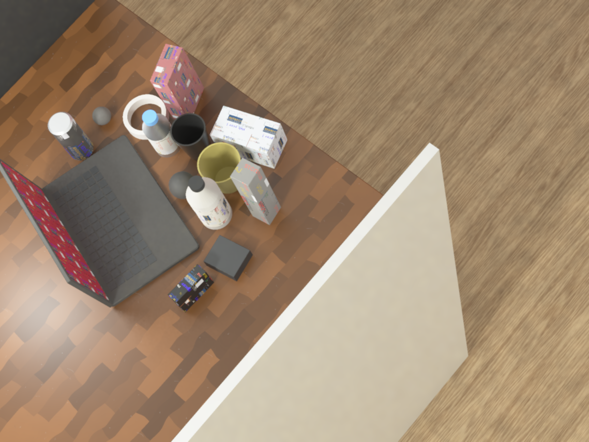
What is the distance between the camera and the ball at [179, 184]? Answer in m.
2.31
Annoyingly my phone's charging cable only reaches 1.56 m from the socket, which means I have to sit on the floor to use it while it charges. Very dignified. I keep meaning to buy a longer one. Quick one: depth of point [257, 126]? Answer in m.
2.3
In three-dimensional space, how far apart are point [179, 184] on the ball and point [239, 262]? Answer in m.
0.21
